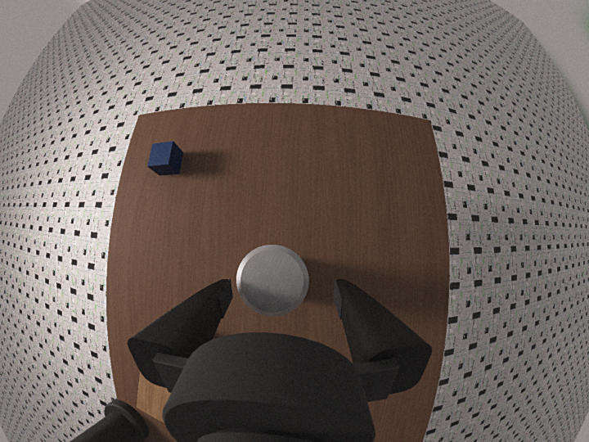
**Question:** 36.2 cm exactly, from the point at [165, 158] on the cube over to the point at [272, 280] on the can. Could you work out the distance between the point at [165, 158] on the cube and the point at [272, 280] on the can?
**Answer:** It comes to 36.2 cm.

